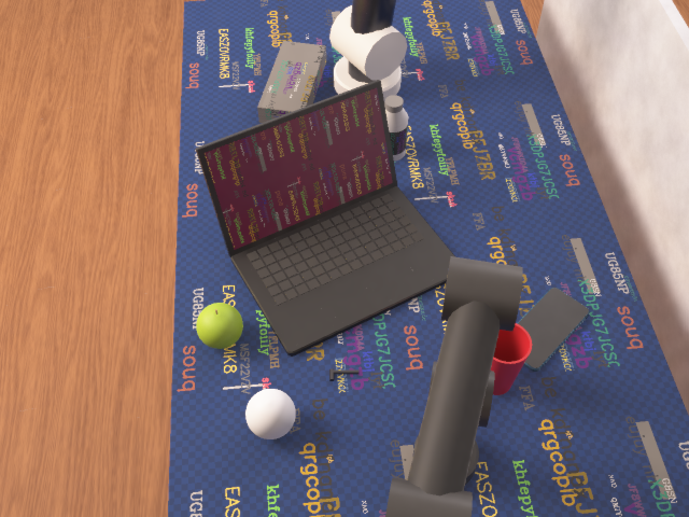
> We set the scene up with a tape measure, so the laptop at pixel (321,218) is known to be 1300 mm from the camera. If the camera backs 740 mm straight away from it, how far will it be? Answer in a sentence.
Going by the figure you gave, it's 2040 mm.
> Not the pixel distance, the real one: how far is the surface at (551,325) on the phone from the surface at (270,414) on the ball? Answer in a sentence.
The vector from the surface at (551,325) on the phone to the surface at (270,414) on the ball has a length of 438 mm.
